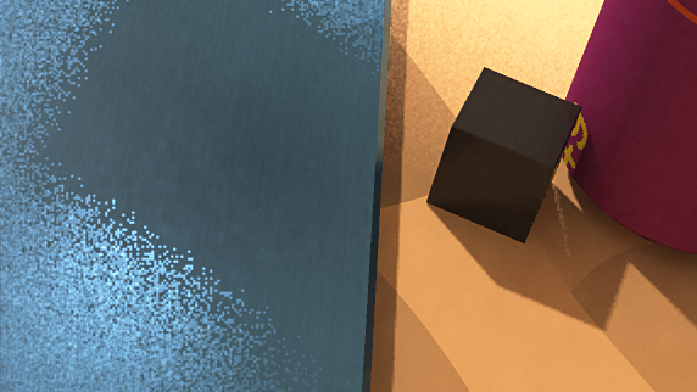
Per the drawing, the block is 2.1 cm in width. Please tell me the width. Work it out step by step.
Real span = 2.1 cm (given)
No estimate is needed, so the answer is 2.1 cm.
